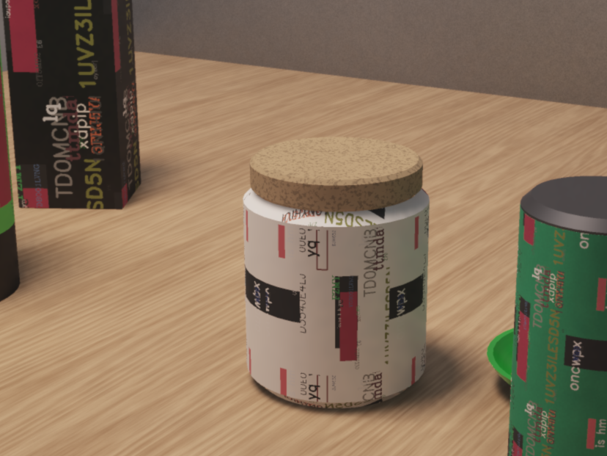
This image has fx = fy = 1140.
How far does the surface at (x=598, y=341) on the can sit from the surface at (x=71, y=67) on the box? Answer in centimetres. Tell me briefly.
About 49 cm.

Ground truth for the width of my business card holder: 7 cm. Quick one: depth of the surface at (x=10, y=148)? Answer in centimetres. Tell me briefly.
About 100 cm from the camera.

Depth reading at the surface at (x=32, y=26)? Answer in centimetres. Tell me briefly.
The depth is 79 cm.

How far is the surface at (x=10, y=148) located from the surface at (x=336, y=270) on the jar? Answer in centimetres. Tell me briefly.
That's roughly 57 cm.

